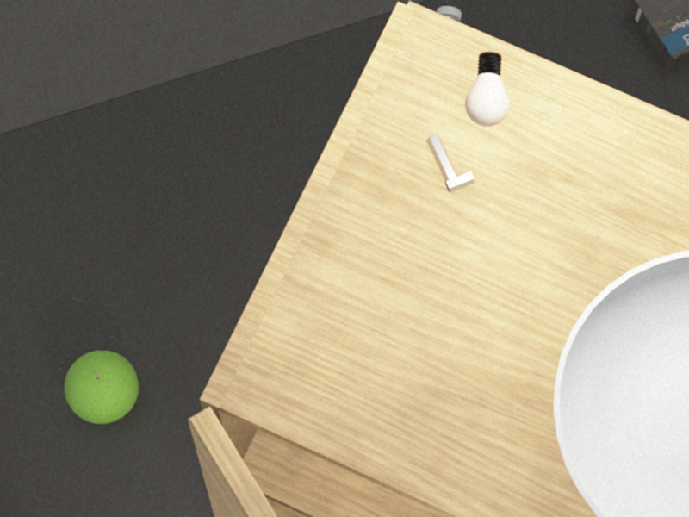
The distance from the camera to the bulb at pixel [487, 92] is 114.6cm.
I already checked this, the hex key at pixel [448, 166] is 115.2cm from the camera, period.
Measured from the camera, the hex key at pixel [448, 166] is 115.2cm away.
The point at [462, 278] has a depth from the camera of 114cm.
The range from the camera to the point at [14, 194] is 181.5cm.
